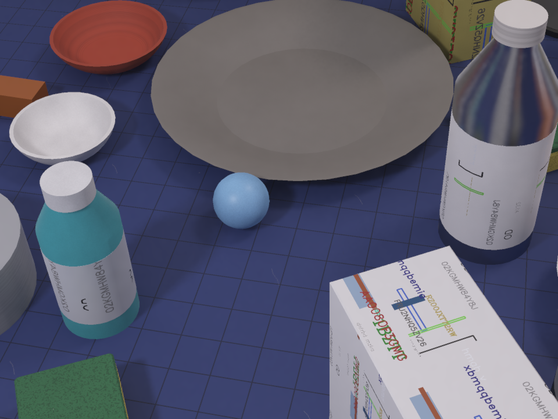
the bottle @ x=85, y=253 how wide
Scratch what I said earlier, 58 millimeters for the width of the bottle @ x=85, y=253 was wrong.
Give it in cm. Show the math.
Distance from the camera ≈ 55.4 cm
Opposite edges: (44, 259), (125, 239)
Size in pixels = √((125 - 44)² + (259 - 239)²) = 83 px
Focal length ≈ 920 px
Actual size = distance from the camera × size in pixels / focal length = 55.4 × 83 / 920 = 5.0 cm
